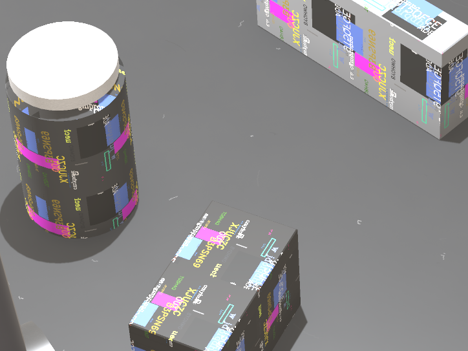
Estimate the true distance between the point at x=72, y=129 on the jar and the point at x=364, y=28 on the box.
26 centimeters
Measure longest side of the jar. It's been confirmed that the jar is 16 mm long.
Roughly 16 centimeters. The 16 mm figure must have the wrong number or unit.
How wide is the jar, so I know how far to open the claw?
8 centimeters
